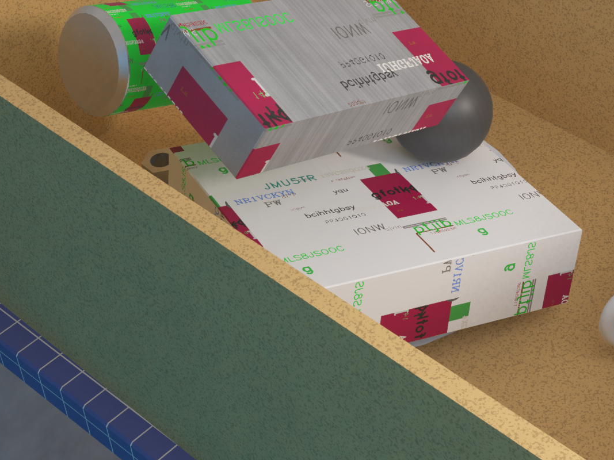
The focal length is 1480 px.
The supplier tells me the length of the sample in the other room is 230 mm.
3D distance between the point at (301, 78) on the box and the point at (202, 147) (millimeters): 160
